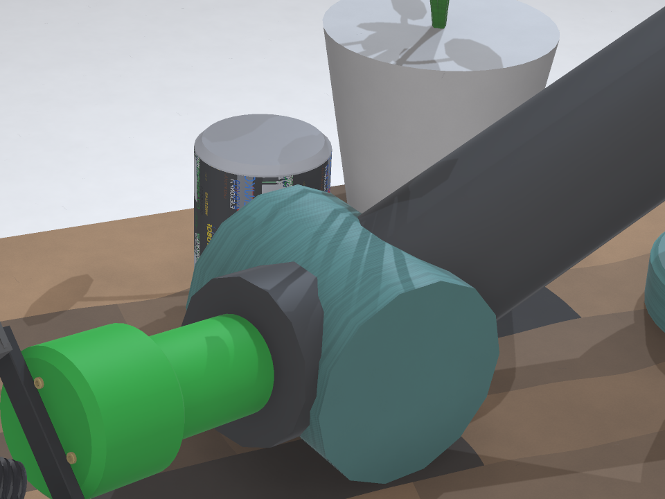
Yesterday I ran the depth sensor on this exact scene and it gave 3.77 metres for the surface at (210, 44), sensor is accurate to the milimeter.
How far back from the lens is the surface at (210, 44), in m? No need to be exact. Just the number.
3.77
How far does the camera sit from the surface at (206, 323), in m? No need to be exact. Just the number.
0.83
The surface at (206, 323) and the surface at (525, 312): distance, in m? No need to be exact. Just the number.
0.29
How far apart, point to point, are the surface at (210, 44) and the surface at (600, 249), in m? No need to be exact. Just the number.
2.71
